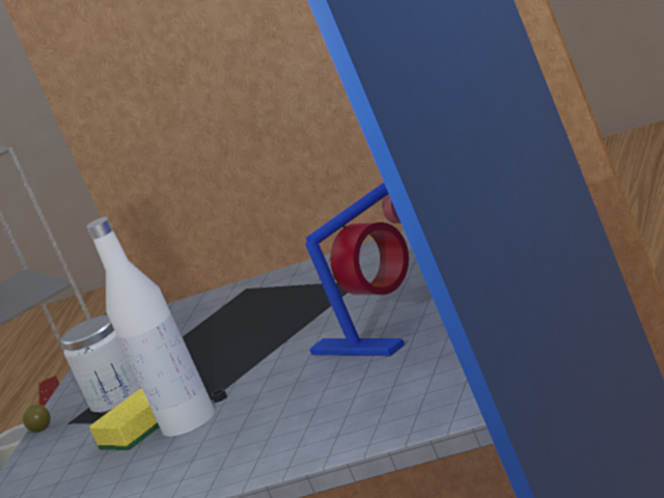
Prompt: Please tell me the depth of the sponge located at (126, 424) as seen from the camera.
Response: 338 centimeters.

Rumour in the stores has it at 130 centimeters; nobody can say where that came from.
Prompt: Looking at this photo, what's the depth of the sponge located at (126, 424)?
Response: 338 centimeters.

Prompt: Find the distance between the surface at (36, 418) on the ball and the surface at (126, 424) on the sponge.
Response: 24 centimeters.

